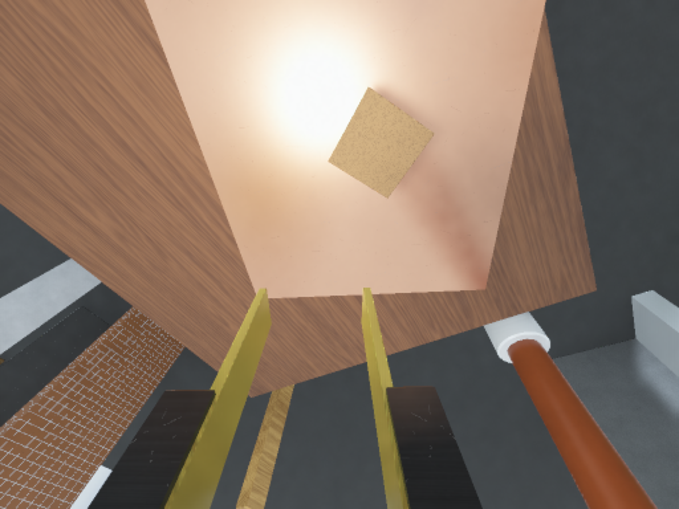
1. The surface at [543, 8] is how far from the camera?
around 261mm
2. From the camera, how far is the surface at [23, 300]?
around 1128mm
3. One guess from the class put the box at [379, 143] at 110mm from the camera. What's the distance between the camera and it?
around 277mm
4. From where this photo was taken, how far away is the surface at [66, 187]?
around 414mm
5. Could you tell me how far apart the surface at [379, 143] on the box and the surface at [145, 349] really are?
around 1428mm
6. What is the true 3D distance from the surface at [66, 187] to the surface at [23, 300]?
around 1218mm
